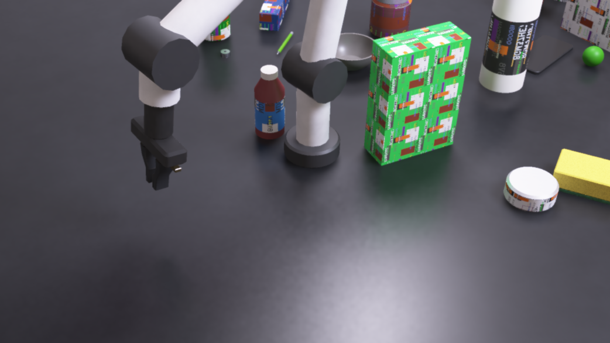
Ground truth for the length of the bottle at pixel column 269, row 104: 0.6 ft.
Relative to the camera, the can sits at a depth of 5.6 ft.
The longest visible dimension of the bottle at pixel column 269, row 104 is 0.6 ft.
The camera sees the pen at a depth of 7.5 ft.
